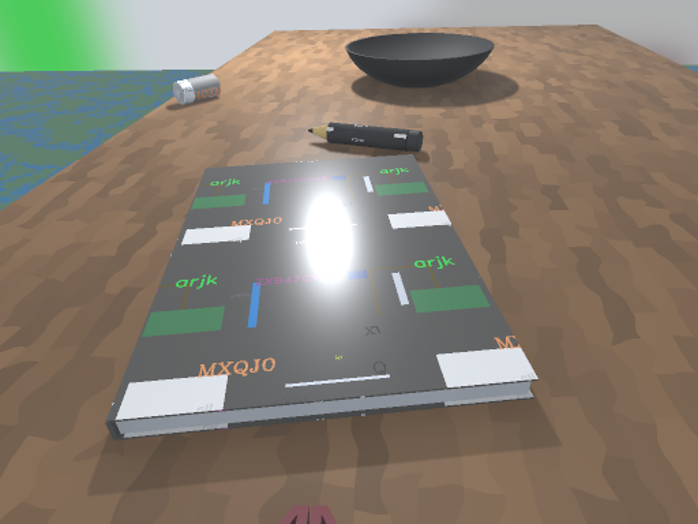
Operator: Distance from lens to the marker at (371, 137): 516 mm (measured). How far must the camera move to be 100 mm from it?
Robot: 416 mm
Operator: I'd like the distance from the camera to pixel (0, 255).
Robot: 367 mm
